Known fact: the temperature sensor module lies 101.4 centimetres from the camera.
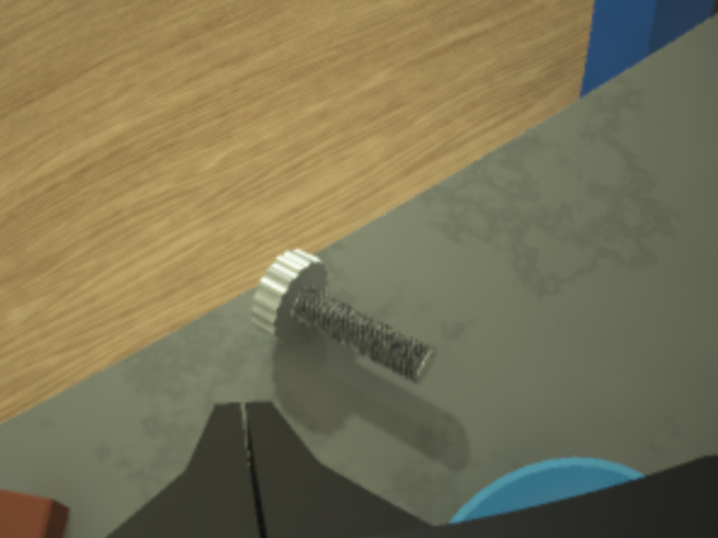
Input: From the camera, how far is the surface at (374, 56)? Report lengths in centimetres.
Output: 159.4
